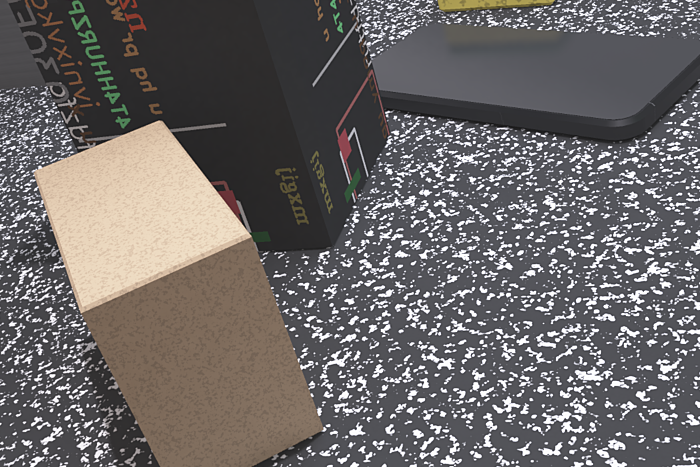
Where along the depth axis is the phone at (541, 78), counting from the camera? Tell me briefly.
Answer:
Looks like 353 millimetres.
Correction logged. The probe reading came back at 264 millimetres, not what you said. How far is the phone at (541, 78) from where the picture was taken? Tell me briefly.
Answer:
264 millimetres from the camera.
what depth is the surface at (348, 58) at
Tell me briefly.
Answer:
245 millimetres from the camera.
